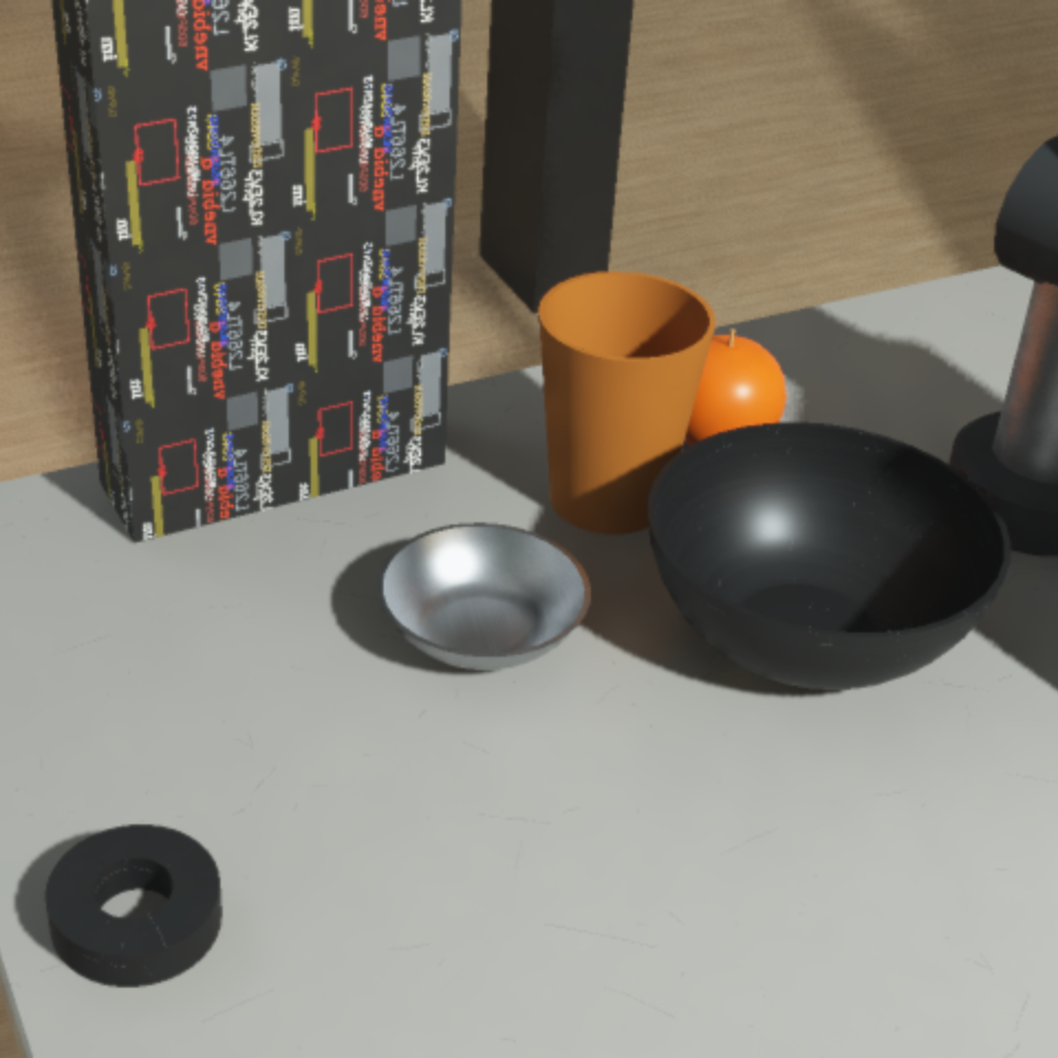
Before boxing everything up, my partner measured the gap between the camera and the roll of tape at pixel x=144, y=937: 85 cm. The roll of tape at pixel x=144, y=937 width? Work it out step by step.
Distance = 85.0 cm (as stated)
Edge pixels: (47, 905), (221, 905)
Apparent size = 221 − 47 = 174 px
Focal length ≈ 1850 px
Real size = distance × apparent size ÷ focal length = 85.0 × 174 ÷ 1850 = 8.0 cm
